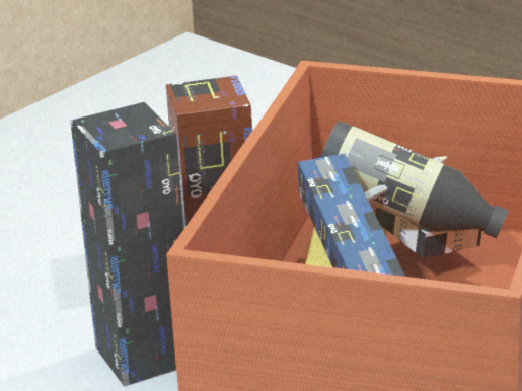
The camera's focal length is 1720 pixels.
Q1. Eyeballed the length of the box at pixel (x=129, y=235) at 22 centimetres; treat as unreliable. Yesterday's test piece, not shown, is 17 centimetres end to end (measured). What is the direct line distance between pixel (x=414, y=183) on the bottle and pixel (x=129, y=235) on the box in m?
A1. 0.29 meters.

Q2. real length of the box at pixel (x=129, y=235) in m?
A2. 0.25 meters.

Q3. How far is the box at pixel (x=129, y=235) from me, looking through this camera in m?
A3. 1.51 meters.

